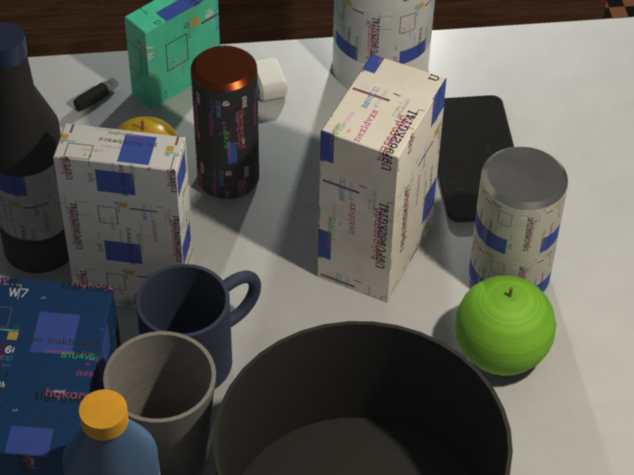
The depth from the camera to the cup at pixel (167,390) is 1.2 metres.
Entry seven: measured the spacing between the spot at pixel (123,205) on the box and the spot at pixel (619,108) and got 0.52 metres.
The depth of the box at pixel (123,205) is 1.295 metres.
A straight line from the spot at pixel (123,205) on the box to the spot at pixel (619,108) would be 0.52 metres long.
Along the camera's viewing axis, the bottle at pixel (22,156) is 1.304 metres out.
